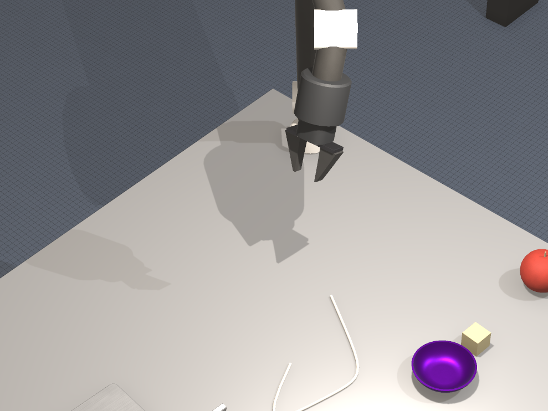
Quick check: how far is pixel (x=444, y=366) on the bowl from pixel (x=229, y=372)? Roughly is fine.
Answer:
0.3 meters.
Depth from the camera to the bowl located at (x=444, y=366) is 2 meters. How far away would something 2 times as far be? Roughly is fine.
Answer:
4 meters.
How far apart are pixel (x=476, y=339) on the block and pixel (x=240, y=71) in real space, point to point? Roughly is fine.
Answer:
1.8 meters.
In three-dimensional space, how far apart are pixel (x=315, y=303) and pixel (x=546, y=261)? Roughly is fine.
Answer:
0.4 meters.
